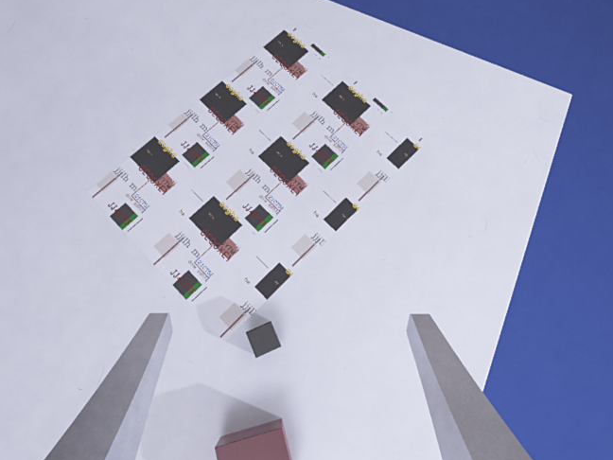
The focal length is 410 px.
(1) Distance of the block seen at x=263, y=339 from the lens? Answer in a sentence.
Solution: That's 36.8 centimeters.
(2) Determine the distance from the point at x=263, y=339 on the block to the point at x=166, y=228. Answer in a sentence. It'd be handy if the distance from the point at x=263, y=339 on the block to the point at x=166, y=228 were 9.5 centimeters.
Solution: They're about 15 centimeters apart.
